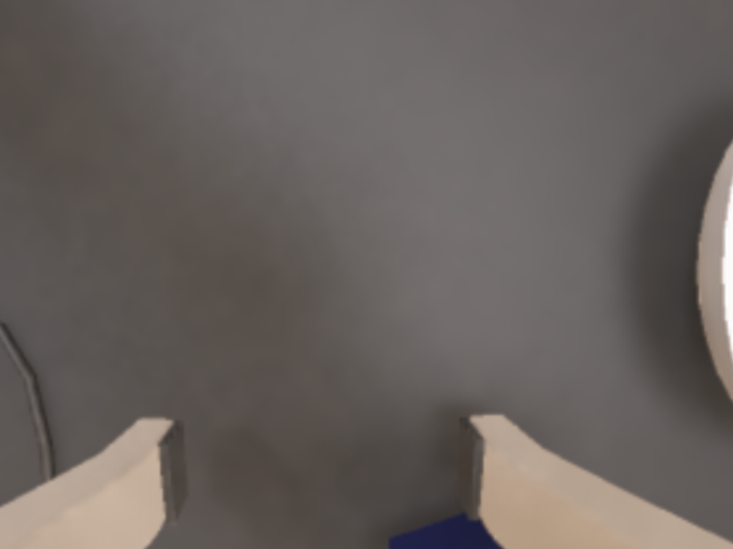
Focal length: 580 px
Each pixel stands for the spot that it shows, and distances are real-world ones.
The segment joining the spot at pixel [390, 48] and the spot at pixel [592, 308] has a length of 9.4 centimetres.
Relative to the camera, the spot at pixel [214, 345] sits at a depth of 15.9 centimetres.
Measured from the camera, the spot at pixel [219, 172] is 16 centimetres away.
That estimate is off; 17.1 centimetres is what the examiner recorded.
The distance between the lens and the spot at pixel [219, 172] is 17.1 centimetres.
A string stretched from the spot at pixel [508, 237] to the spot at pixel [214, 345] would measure 9.3 centimetres.
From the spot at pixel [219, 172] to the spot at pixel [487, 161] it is 8.1 centimetres.
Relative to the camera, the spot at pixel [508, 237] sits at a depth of 16.8 centimetres.
